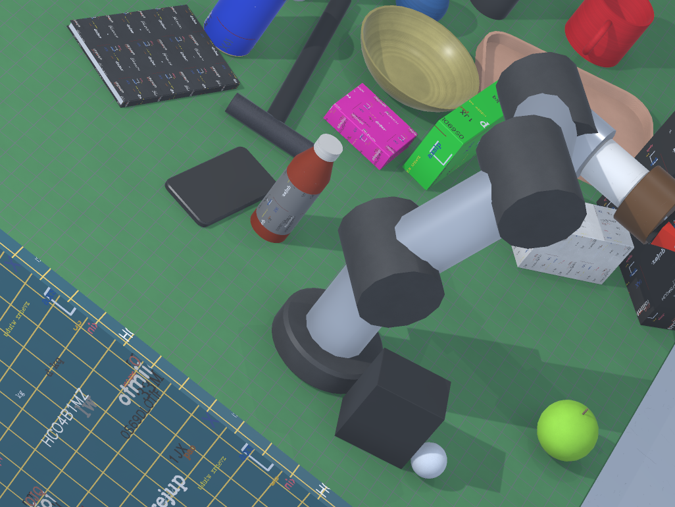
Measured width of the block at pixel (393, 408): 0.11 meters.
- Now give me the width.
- 0.11 meters
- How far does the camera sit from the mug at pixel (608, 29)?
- 3.85 meters
